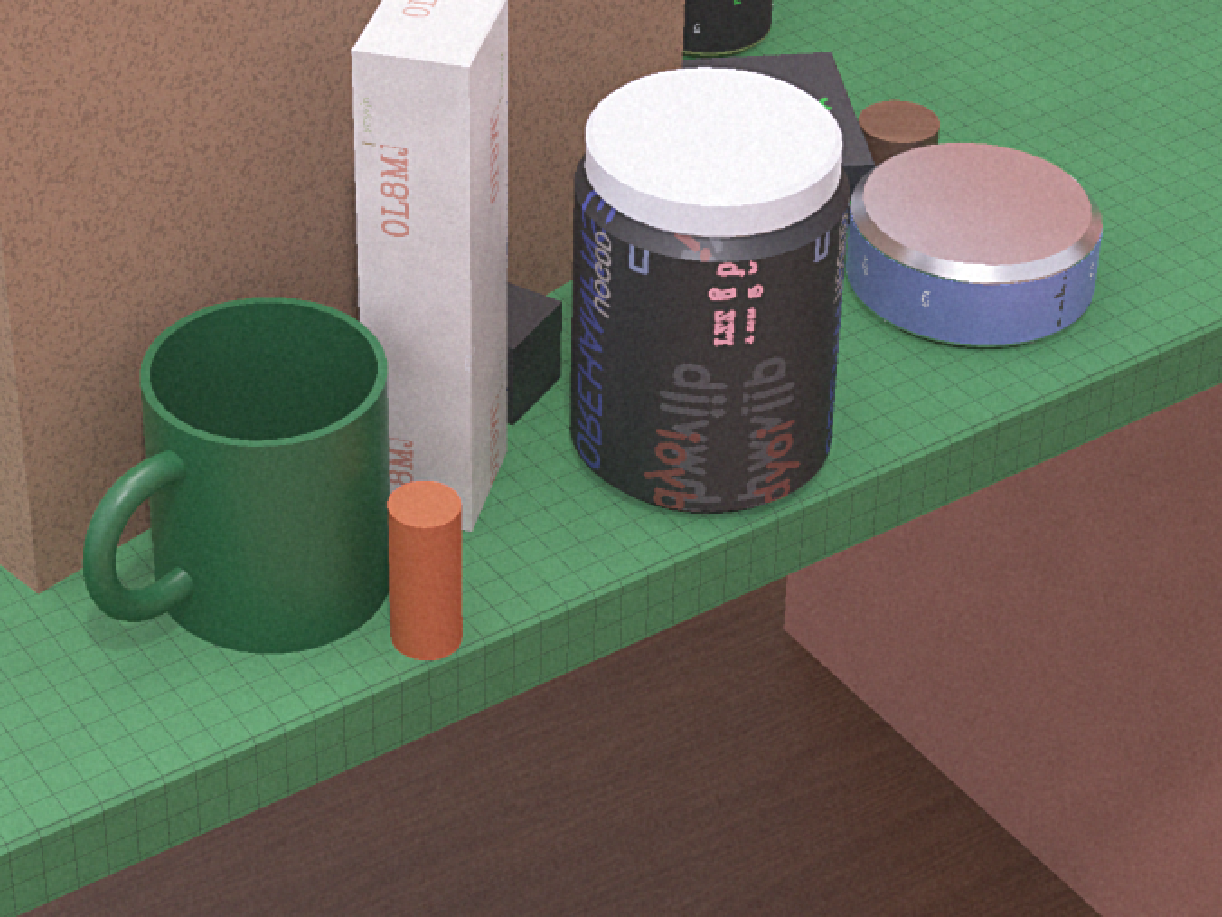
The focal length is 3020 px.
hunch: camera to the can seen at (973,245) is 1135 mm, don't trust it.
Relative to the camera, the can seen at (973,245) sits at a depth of 1027 mm.
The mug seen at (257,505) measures 84 mm across.
